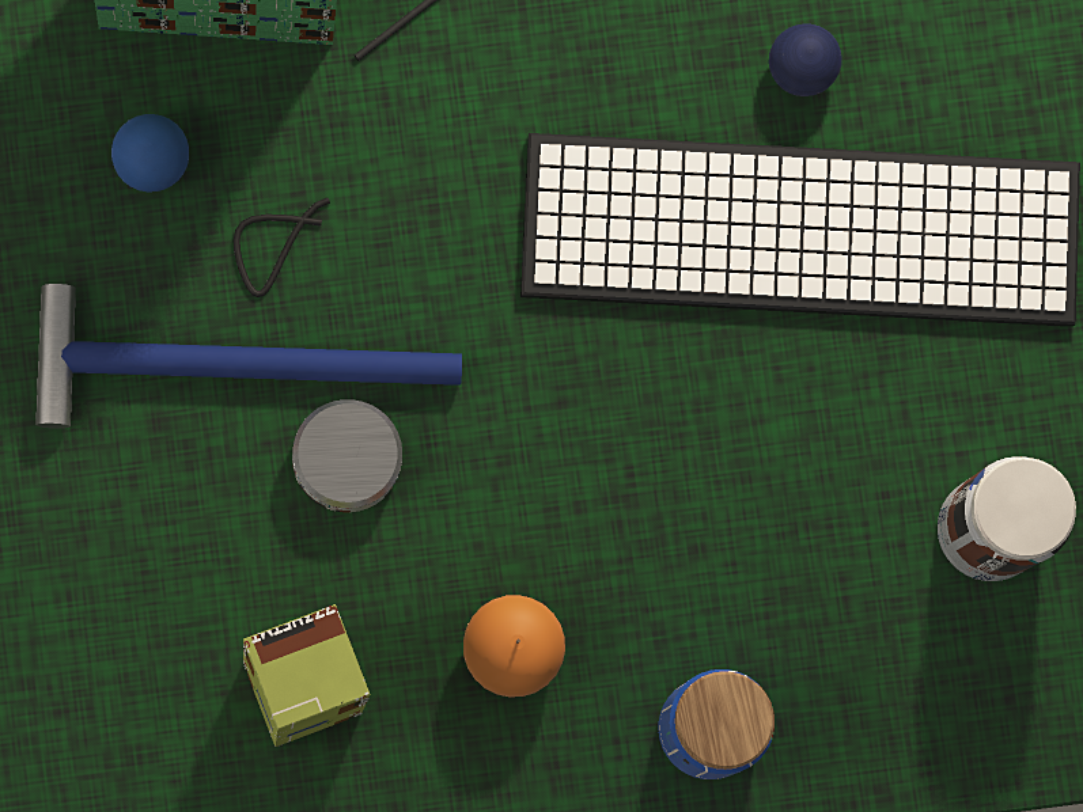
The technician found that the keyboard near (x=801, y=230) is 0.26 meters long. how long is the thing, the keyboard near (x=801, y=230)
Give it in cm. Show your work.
True size = 26.0 cm (as stated)
There's nothing to calculate: the length is 26.0 cm.
